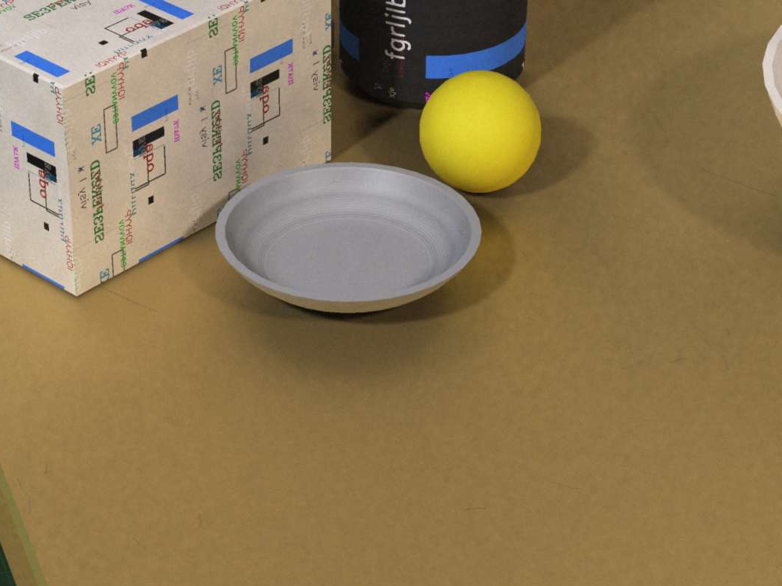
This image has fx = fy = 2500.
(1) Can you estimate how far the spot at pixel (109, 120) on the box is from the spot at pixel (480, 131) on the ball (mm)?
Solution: 123
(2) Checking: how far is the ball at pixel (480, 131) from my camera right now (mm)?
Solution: 798
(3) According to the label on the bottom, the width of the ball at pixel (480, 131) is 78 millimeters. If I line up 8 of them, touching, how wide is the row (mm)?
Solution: 624
